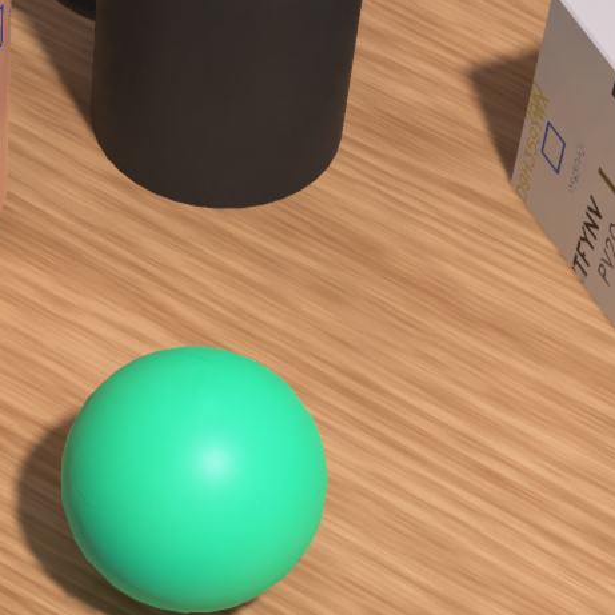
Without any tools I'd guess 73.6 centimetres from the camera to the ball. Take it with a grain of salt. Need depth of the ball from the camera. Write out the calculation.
Real size ≈ 6.5 cm
Edges: (62, 479), (327, 479)
Size in the image = 327 - 62 = 265 px
Focal length ≈ 2860 px
Distance = focal length · real size / size in the image = 2860 · 6.5 / 265 = 70.2 cm
